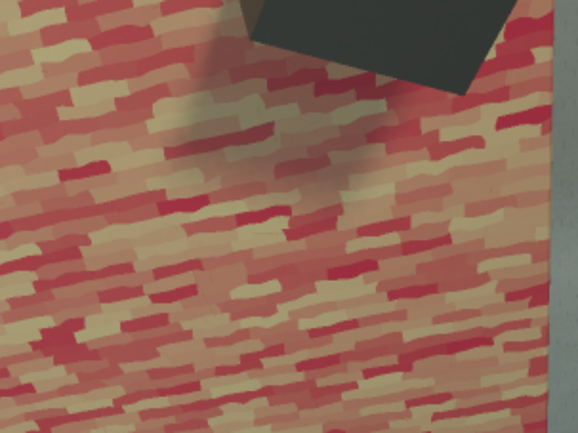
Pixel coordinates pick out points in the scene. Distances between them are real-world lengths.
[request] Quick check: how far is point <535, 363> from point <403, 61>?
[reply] 27.9 cm.
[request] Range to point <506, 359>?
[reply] 59.2 cm.
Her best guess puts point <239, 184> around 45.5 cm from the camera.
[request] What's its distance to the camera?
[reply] 48.6 cm.
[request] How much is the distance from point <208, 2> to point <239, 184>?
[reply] 10.1 cm.
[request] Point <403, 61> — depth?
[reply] 38.3 cm.
